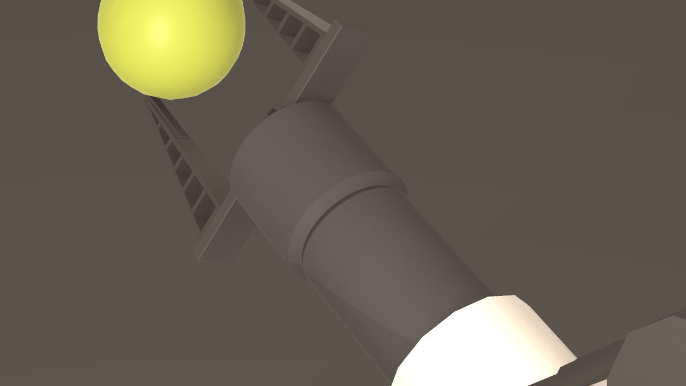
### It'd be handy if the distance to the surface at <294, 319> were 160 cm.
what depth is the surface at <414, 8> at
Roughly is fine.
268 cm.

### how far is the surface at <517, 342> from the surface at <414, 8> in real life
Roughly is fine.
220 cm.

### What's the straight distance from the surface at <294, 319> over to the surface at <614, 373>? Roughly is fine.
167 cm.

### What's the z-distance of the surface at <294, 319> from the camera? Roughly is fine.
200 cm.

